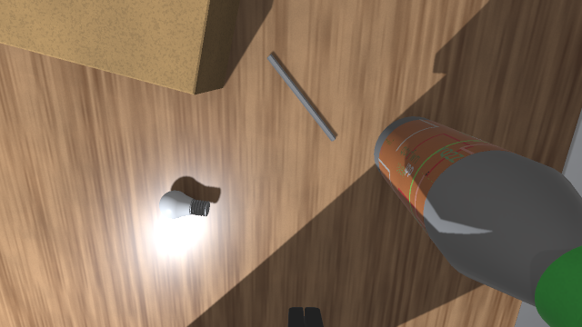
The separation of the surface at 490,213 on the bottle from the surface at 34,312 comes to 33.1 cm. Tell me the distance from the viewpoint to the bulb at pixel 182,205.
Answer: The camera sees the bulb at pixel 182,205 at a depth of 20.1 cm.
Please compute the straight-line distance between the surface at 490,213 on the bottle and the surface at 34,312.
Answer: The Euclidean distance from the surface at 490,213 on the bottle to the surface at 34,312 measures 33.1 cm.
